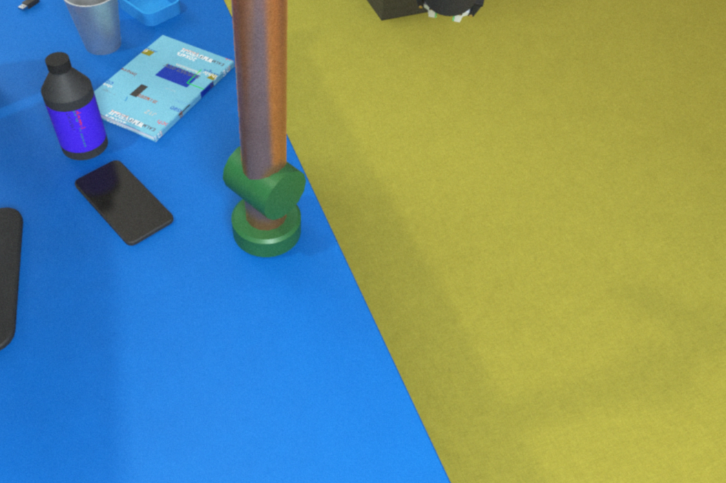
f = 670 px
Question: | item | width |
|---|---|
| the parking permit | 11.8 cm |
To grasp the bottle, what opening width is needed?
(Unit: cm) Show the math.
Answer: Depth: about 90.1 cm
Edge pixels: (49, 113), (95, 98)
Size in pixels = sqrt((95 - 49)^2 + (113 - 98)^2) = 48 px
Actual size = depth * size in pixels / focal length = 90.1 * 48 / 670 = 6.5 cm
